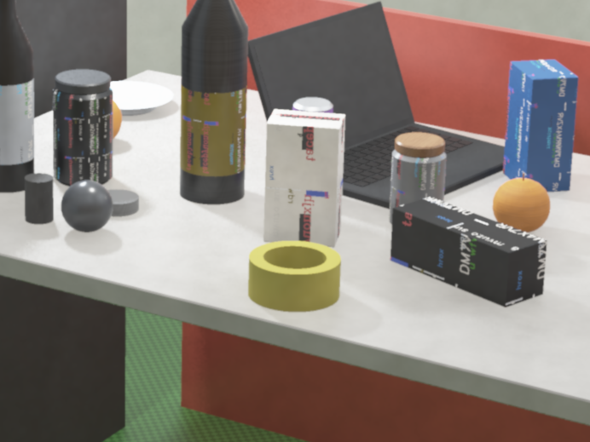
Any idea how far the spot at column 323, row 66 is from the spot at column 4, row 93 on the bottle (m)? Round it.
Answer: About 0.5 m.
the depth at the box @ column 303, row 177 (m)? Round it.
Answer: About 2.8 m.
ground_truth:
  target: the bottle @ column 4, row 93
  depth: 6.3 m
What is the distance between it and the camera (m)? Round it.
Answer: 6.3 m.
